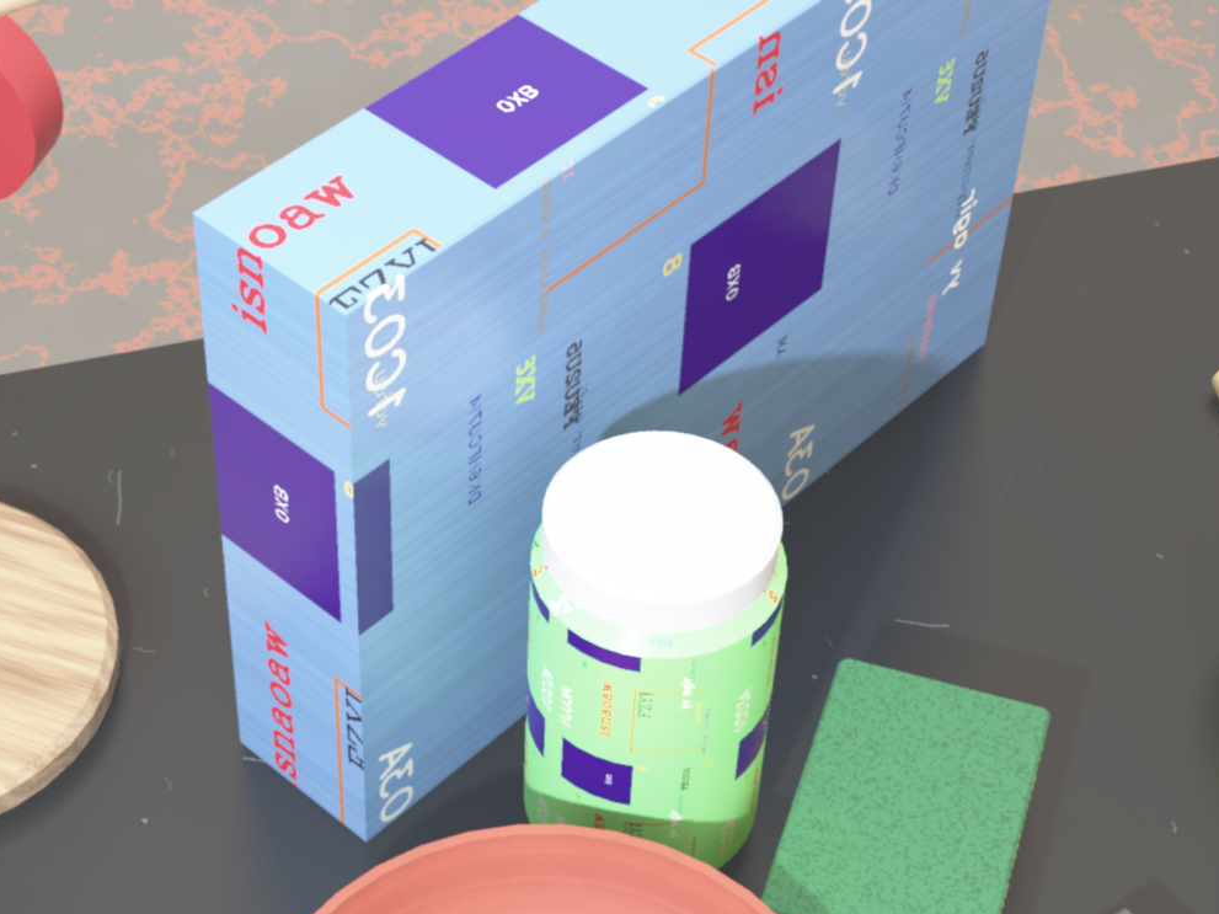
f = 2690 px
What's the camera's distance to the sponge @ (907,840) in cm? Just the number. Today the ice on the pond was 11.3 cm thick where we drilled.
74.4
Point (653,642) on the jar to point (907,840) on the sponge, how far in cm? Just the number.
10.5
